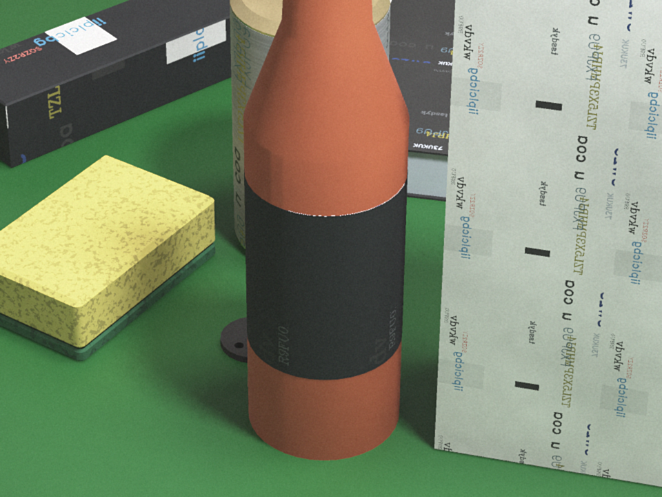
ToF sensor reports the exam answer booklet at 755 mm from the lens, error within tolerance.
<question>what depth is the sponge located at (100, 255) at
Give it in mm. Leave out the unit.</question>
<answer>910</answer>
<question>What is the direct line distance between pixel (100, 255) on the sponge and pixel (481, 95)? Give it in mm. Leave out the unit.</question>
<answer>216</answer>
